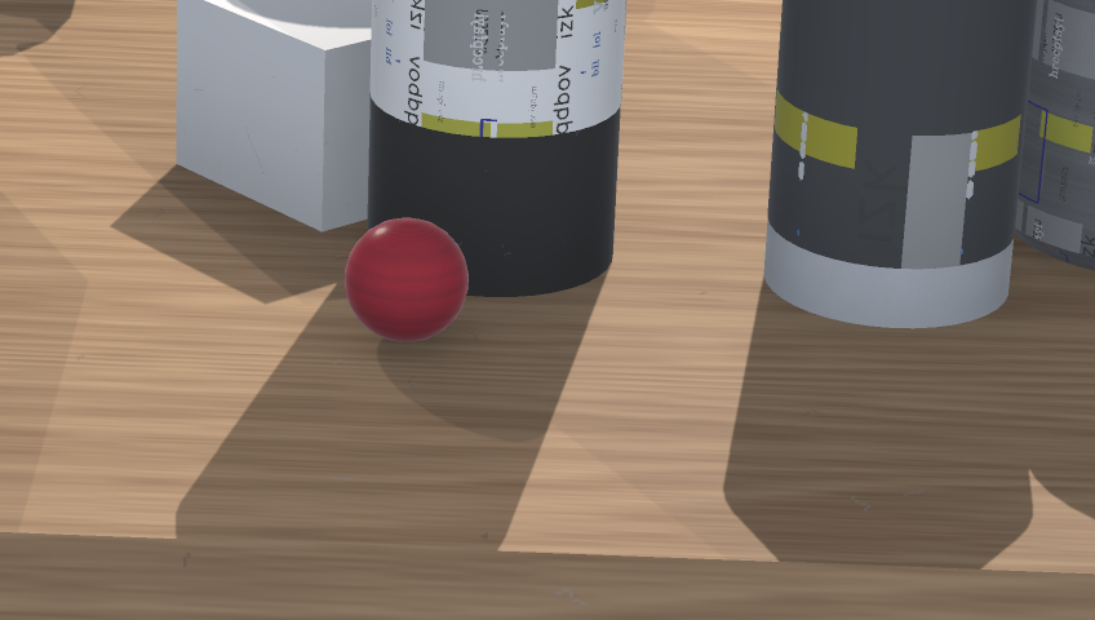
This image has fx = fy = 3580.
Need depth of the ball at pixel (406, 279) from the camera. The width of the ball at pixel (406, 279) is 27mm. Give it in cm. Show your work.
Real span: about 2.7 cm (as stated)
Endpoints: (345, 280), (468, 280)
Span in pixels = 468 - 345 = 123 px
Depth = focal length * real span / span in pixels = 3580 * 2.7 / 123 = 78.6 cm
